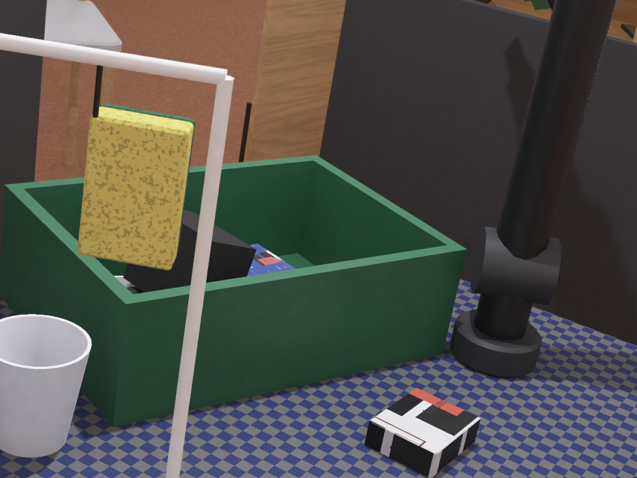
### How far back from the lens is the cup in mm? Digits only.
940

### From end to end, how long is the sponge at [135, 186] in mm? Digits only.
91

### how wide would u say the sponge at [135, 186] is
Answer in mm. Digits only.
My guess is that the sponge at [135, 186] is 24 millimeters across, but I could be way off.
58

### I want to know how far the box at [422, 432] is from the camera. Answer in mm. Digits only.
1046

